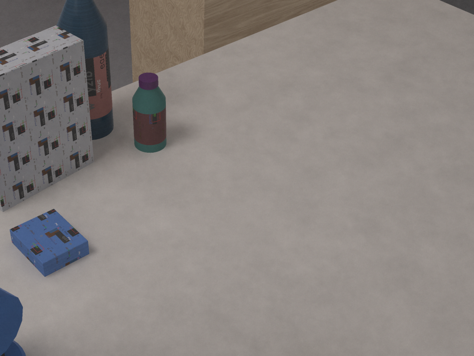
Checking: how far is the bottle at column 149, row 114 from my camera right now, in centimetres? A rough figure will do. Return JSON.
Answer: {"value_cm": 121}
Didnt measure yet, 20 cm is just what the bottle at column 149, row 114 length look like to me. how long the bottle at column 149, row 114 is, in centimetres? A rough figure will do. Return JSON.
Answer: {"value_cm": 13}
